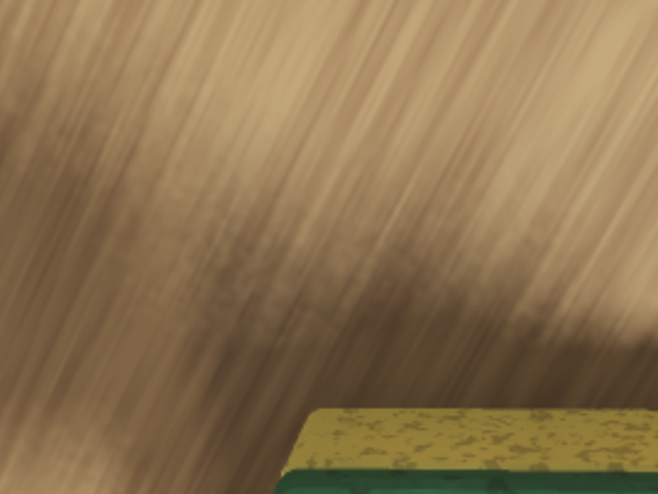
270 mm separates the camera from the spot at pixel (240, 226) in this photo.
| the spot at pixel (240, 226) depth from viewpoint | 270 mm |
